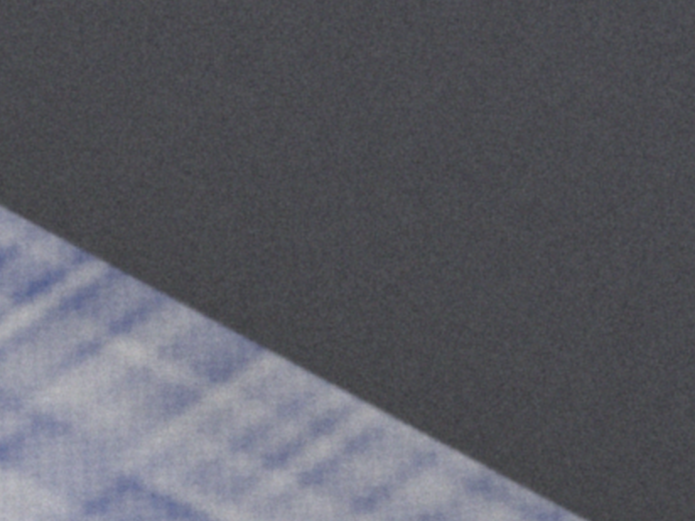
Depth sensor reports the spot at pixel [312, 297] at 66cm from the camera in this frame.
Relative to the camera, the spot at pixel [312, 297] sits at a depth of 66cm.
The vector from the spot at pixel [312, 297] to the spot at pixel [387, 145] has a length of 3.1cm.
